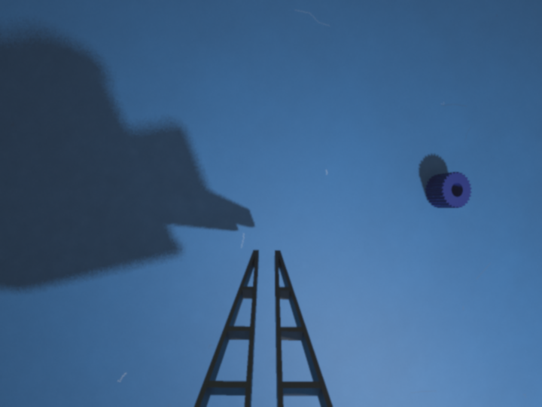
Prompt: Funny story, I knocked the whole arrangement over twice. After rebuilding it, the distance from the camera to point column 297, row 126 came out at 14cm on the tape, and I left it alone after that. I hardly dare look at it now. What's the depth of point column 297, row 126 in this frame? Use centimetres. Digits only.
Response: 14

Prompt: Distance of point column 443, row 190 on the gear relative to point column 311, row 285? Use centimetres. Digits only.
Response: 10.1

